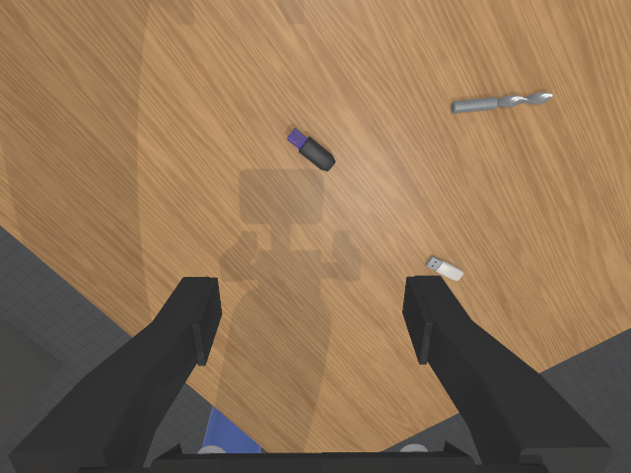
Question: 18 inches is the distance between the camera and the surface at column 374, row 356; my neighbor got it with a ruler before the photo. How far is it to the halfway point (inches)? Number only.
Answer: 9

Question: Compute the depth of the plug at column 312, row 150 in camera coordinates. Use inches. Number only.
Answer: 13.4

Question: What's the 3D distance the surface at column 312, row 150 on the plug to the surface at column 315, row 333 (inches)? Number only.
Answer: 8.2

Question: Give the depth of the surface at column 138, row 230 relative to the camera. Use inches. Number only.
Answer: 15.1

